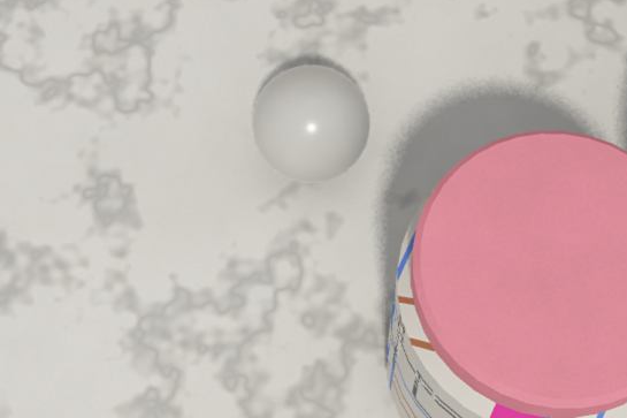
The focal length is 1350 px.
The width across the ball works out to 4.2 cm.
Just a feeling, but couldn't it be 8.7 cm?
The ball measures 4.2 cm across.
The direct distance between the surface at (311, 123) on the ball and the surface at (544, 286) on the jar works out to 12.7 cm.
